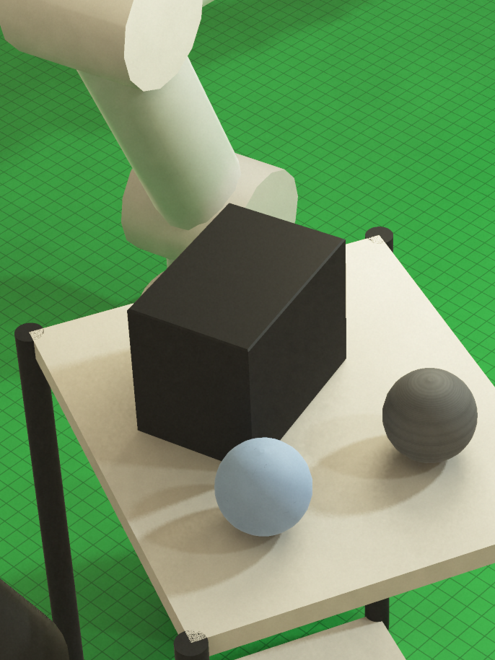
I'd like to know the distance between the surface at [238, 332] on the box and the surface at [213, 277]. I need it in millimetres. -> It comes to 41 mm.
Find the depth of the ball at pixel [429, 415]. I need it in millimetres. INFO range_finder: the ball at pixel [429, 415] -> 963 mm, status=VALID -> It's 963 mm.
